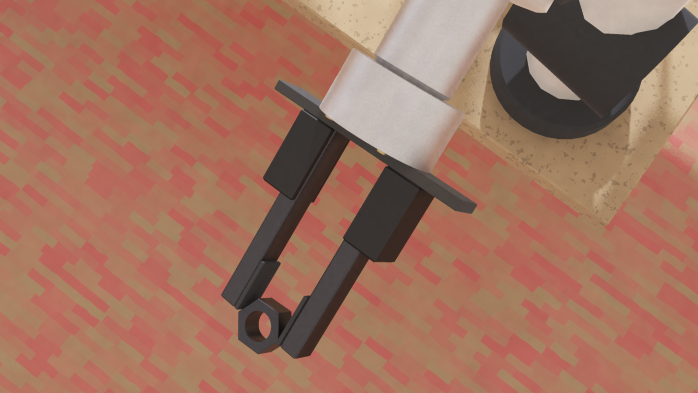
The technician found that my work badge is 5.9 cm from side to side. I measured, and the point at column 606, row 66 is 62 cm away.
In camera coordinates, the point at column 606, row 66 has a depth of 62 cm.
